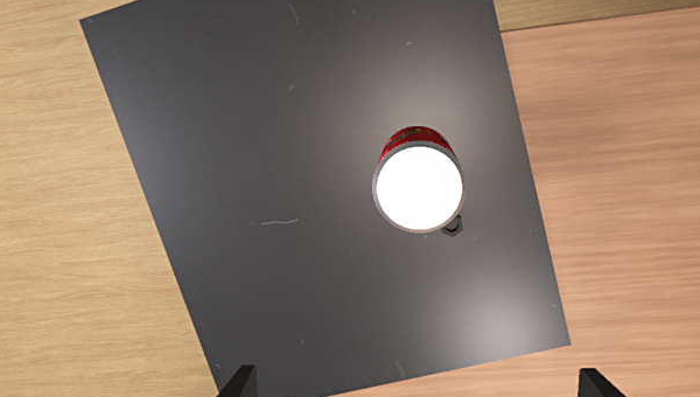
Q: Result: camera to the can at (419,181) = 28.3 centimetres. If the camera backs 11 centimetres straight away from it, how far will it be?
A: 39.3 centimetres
